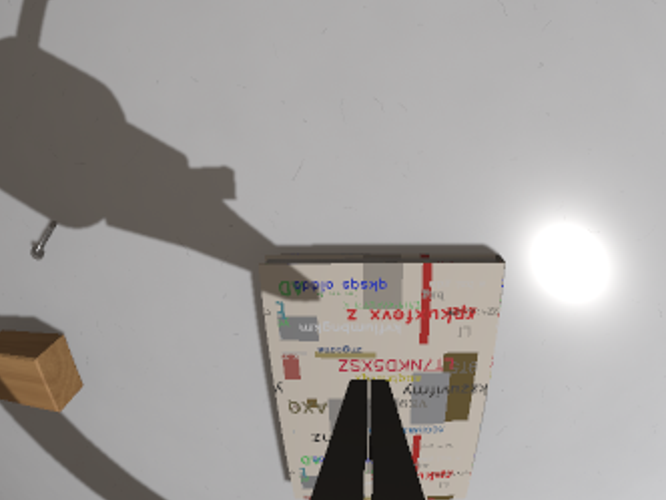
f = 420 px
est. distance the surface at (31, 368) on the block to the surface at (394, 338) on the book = 22.7 cm.
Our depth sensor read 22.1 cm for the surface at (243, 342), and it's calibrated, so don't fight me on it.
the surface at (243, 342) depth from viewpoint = 22.1 cm.
